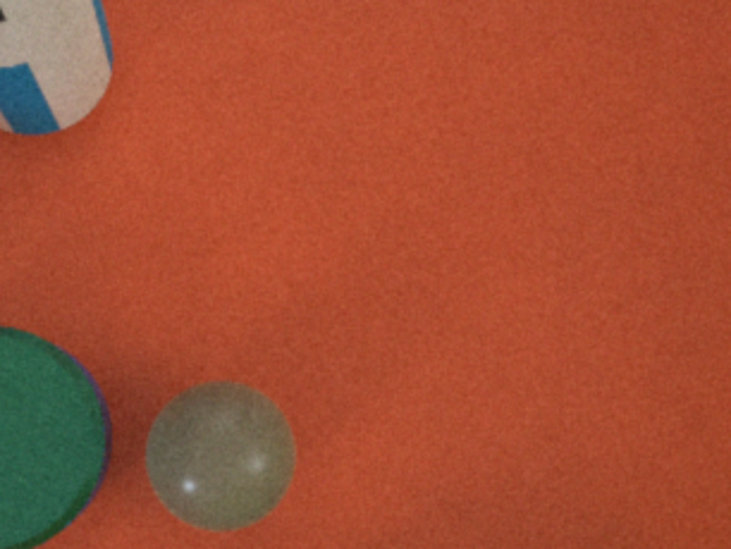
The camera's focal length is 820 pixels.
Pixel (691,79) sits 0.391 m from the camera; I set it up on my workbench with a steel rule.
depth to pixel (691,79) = 0.391 m
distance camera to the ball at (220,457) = 0.27 m
